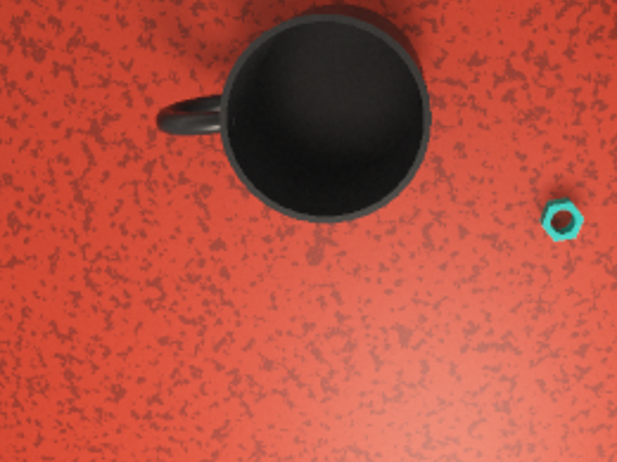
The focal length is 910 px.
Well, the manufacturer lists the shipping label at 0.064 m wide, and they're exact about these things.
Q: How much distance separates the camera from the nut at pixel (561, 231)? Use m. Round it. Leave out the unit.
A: 0.46
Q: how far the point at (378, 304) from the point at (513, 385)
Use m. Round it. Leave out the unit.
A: 0.09
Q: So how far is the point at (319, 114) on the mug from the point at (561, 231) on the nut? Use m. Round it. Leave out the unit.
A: 0.14
